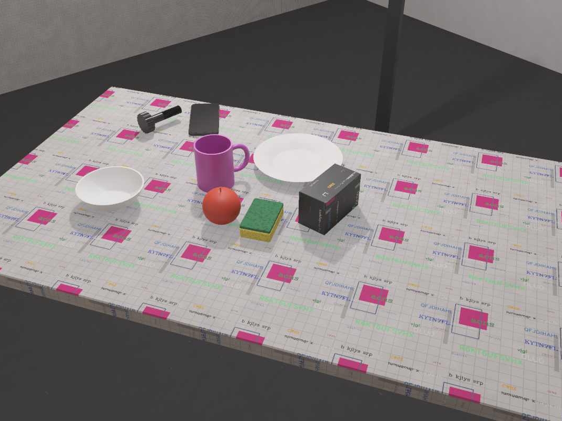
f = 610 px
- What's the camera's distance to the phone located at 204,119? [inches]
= 56.8
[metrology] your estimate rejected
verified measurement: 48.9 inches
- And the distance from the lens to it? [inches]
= 48.9
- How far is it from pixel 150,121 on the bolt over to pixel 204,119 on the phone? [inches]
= 4.4
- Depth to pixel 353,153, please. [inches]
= 45.5
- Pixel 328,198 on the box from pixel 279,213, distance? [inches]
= 3.6
